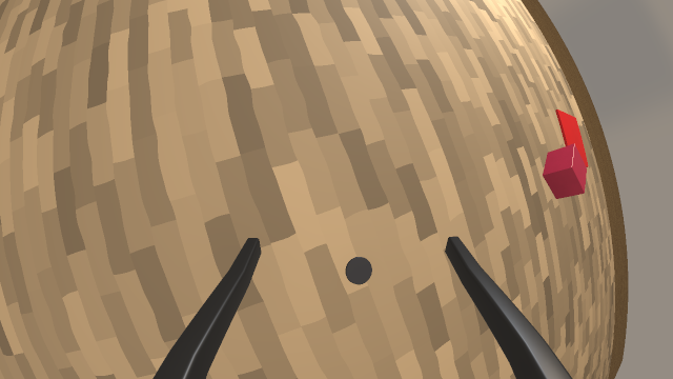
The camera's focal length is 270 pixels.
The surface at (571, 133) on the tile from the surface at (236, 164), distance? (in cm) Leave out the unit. 48.6
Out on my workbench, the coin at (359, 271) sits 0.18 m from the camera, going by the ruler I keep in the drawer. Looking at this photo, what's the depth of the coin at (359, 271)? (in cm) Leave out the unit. 18
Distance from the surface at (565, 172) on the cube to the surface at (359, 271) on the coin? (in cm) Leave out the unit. 28.2
